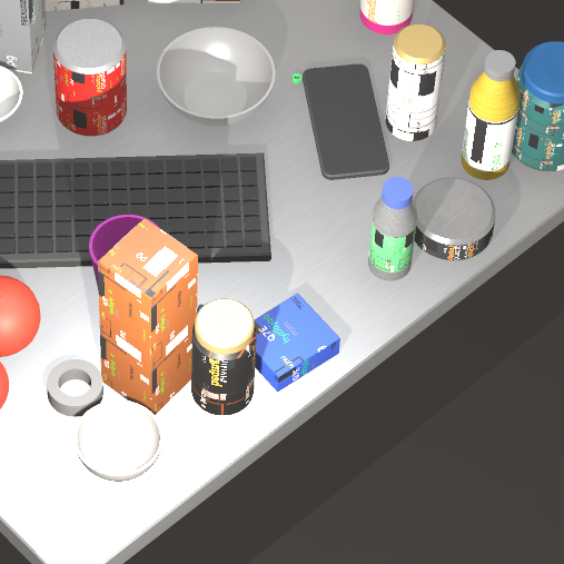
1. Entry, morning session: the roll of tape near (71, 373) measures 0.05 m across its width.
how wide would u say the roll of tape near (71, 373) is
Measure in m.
0.05 m
